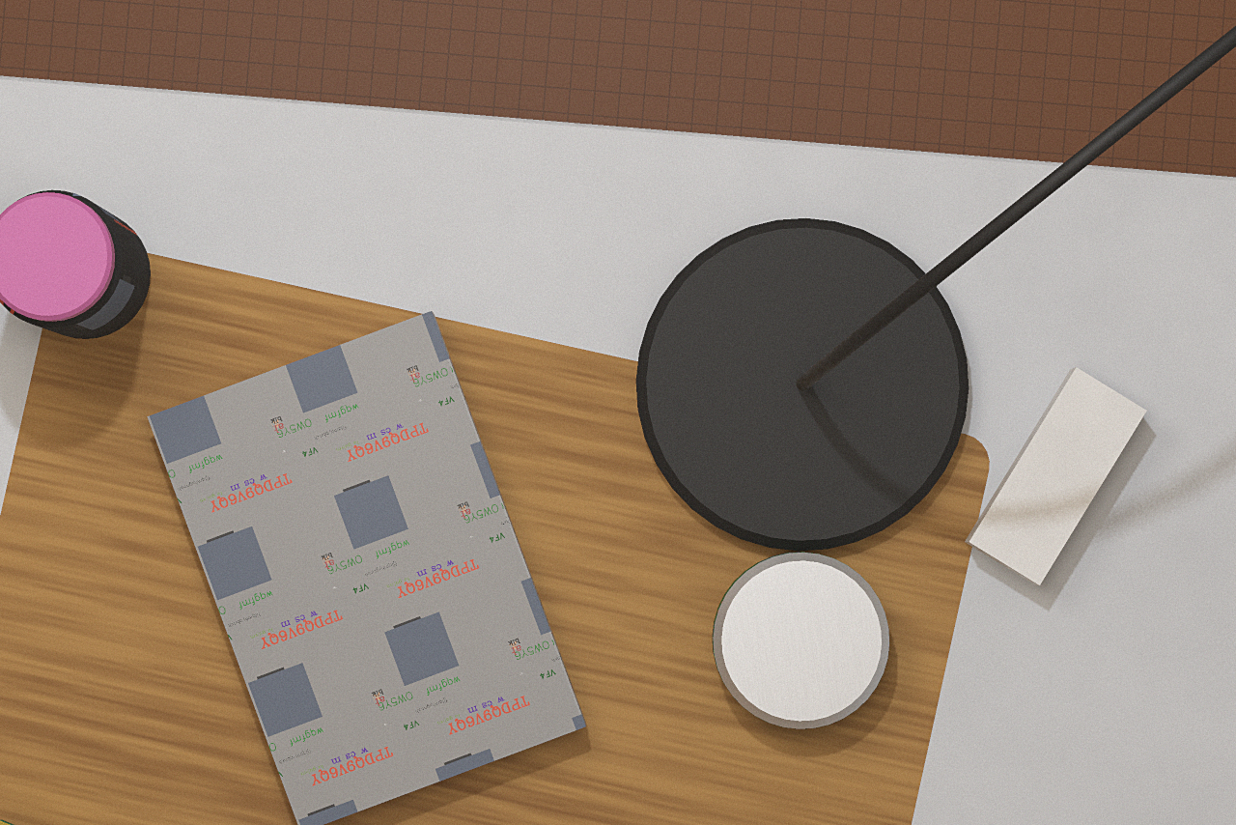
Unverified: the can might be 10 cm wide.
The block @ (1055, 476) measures 4 cm across.
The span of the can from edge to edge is 8 cm.
